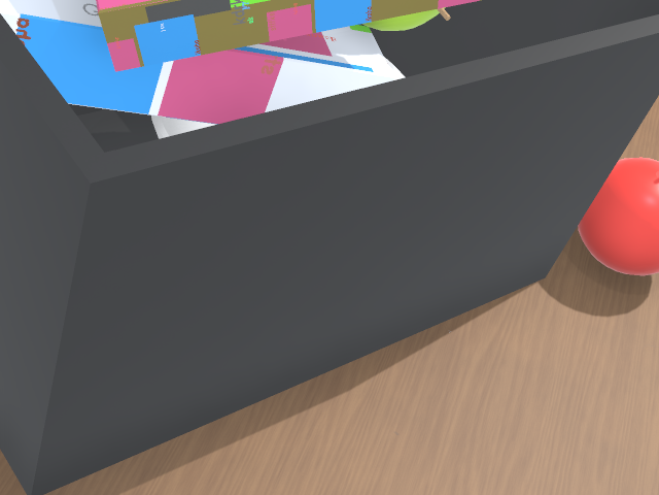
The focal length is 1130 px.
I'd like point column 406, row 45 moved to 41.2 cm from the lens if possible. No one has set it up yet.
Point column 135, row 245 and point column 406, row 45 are 31.4 cm apart.
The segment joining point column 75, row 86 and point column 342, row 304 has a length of 14.2 cm.
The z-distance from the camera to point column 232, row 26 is 44.3 cm.
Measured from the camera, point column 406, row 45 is 63 cm away.
